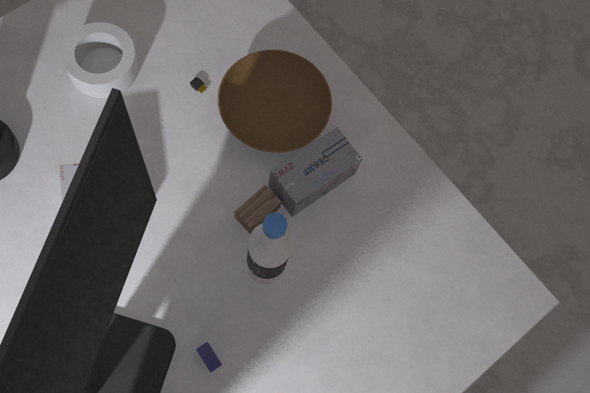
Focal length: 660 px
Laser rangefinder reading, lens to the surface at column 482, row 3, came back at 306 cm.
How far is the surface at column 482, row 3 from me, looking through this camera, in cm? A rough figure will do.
306 cm
